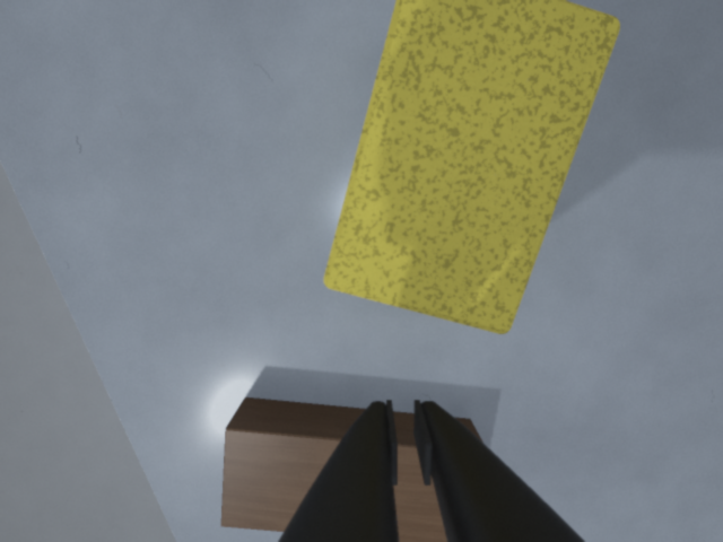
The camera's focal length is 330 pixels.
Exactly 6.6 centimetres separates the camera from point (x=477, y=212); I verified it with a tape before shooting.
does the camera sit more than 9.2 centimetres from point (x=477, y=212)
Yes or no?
no
